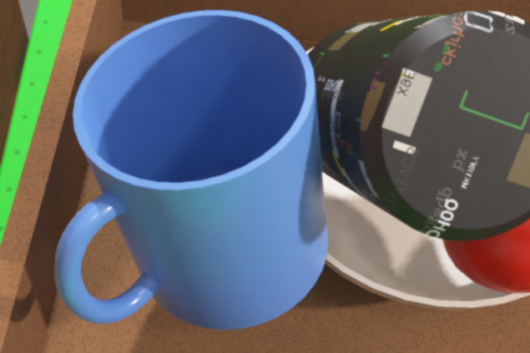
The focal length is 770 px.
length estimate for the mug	13.5 cm
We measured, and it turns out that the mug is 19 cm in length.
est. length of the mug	19 cm
